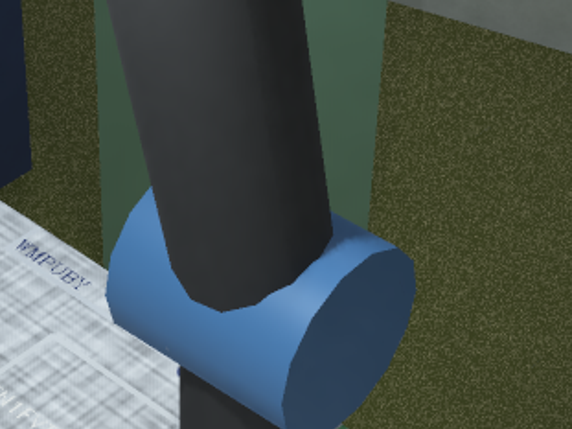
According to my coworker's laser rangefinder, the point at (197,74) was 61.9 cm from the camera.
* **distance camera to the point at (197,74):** 61.9 cm.
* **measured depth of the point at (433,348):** 235 cm.
